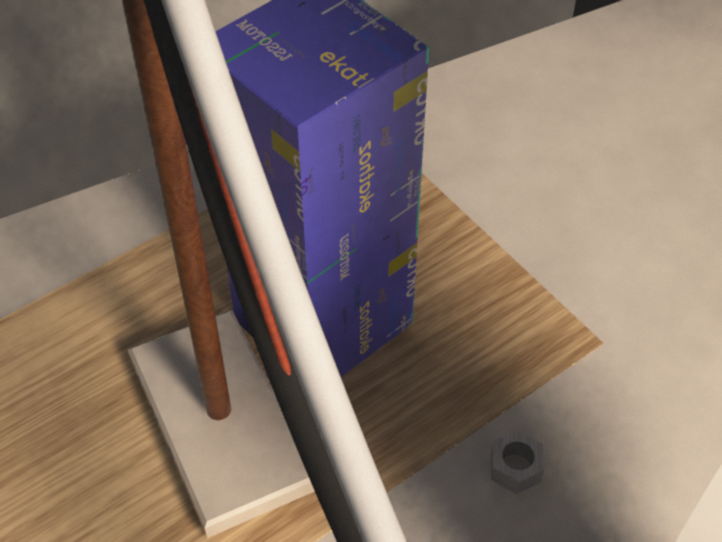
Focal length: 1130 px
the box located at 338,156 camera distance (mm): 487
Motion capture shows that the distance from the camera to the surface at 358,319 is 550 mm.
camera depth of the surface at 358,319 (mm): 550
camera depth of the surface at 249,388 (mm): 556
